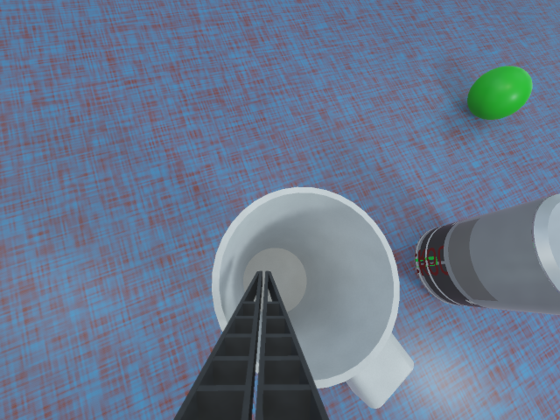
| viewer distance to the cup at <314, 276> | 20.1 cm |
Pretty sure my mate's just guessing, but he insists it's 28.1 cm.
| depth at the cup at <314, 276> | 20.1 cm |
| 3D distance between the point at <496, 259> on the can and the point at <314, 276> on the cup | 12.2 cm |
